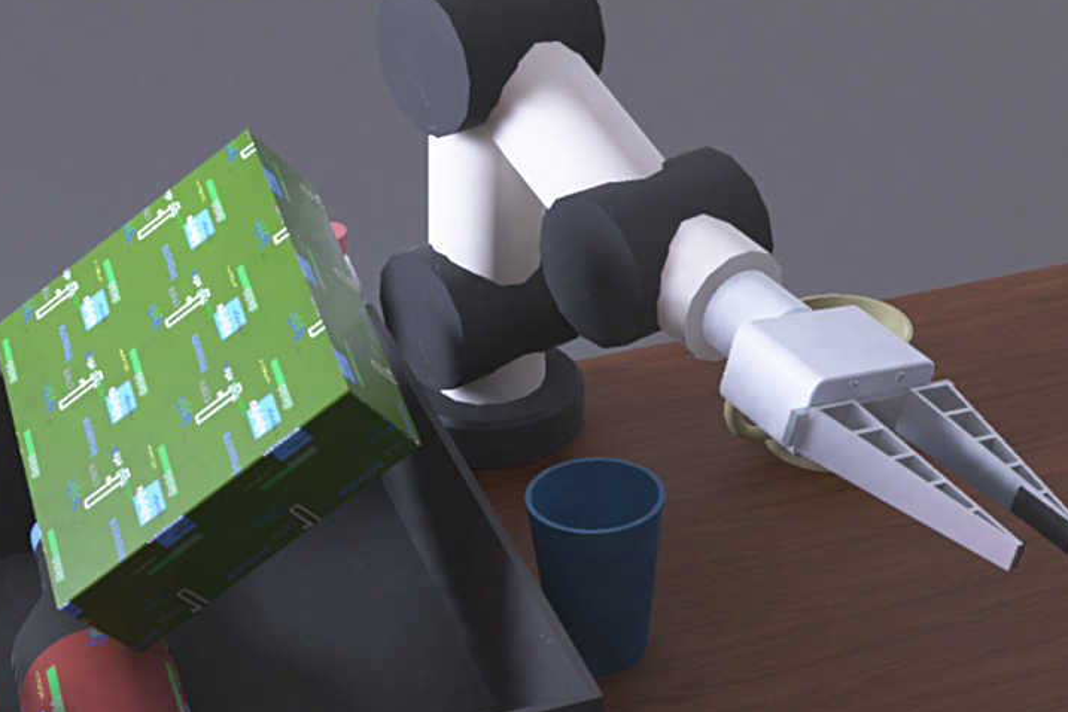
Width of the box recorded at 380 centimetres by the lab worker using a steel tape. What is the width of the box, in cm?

That 380 centimetres doesn't fit this picture. I'd estimate 19 centimetres.

